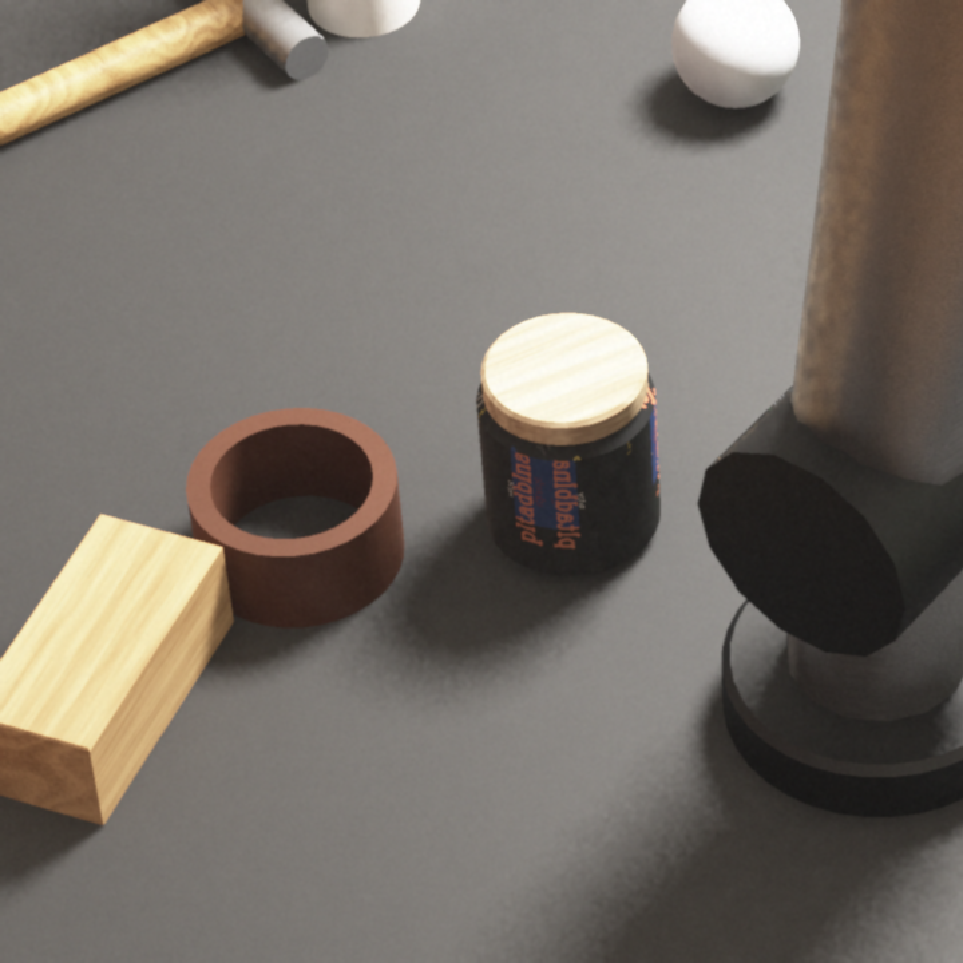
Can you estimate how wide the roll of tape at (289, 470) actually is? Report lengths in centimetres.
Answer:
10cm
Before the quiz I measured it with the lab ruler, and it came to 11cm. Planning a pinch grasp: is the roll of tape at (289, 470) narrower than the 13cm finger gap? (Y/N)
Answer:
Y
